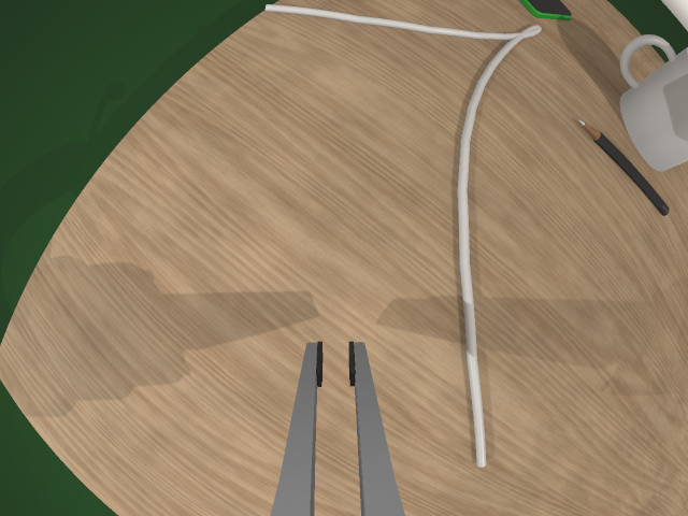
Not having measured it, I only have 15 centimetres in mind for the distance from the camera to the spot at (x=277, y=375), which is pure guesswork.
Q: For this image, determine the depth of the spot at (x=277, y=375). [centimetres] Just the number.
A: 16
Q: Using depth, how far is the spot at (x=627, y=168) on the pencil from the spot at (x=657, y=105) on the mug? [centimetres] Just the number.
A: 7
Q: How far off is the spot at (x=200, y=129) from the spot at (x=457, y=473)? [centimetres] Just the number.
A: 26
